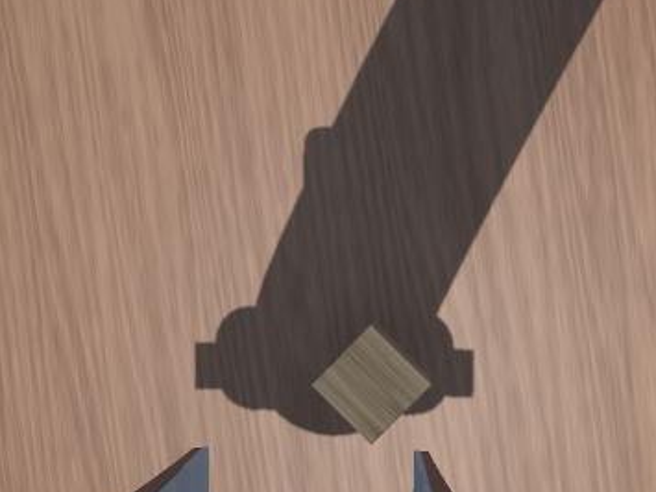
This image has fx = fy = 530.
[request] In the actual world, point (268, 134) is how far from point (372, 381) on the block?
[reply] approximately 11.3cm
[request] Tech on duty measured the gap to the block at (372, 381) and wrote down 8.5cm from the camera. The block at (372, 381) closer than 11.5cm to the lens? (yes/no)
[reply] yes
